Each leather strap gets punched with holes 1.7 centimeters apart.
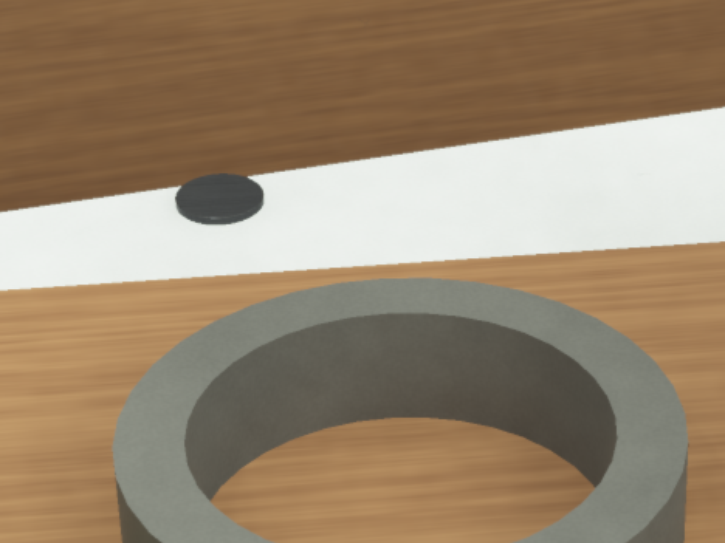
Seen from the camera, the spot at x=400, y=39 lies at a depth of 95 centimeters.
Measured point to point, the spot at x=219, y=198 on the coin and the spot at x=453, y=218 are 5.1 centimeters apart.
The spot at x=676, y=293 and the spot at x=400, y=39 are 40.6 centimeters apart.
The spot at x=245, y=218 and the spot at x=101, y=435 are 8.6 centimeters apart.
